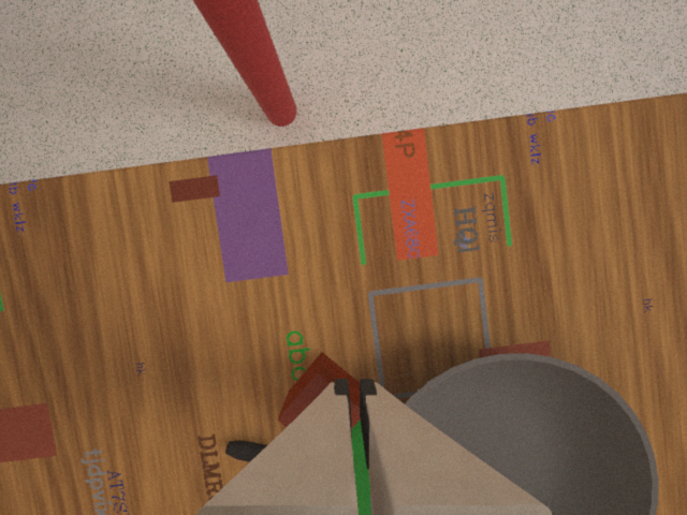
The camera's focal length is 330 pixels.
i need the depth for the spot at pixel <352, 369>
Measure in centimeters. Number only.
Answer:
18.1
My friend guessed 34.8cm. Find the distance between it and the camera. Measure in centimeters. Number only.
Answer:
18.1
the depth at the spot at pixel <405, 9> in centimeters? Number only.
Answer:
91.4
